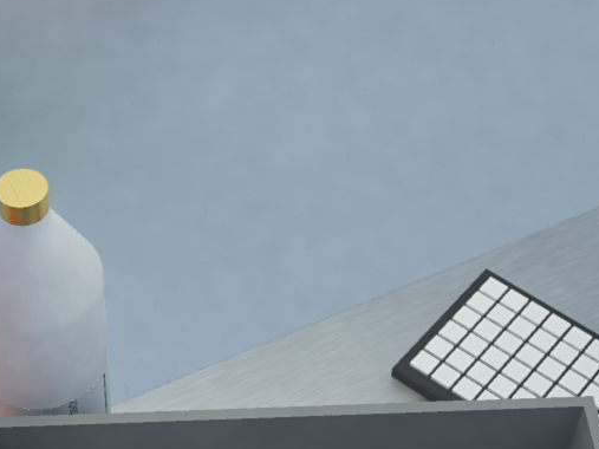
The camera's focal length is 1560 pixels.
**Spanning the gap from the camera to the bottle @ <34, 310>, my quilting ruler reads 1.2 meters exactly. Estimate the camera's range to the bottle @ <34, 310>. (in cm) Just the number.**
120

